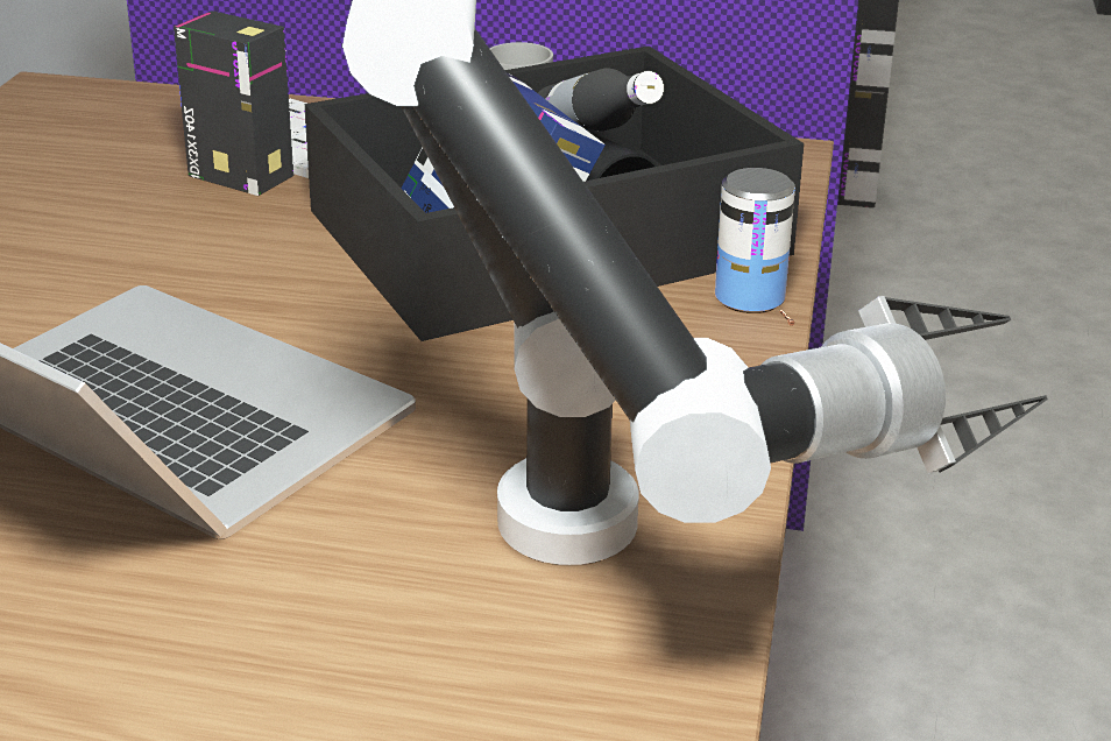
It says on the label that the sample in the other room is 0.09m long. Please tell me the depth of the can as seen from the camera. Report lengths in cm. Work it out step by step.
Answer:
True size ≈ 13.4 cm
Endpoints: (749, 313), (759, 167)
Apparent size = √((759 - 749)² + (313 - 167)²) = 146 px
Focal length ≈ 1640 px
Distance from the camera = focal length × true size / apparent size = 1640 × 13.4 / 146 = 150.5 cm
